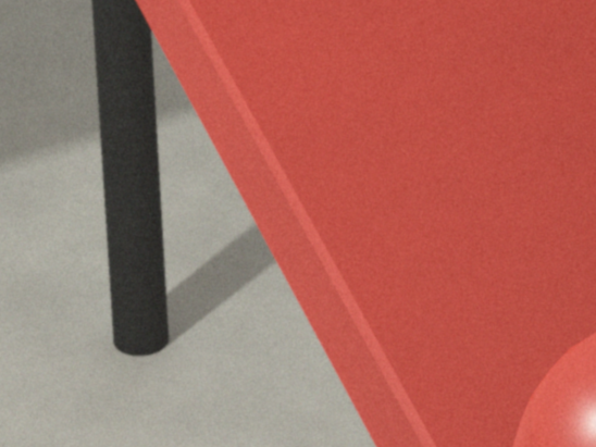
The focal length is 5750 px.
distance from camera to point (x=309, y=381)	9.3 ft
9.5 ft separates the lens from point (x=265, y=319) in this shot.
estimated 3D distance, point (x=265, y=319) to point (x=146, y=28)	0.6 ft
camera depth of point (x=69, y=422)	9.3 ft
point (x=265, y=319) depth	9.5 ft
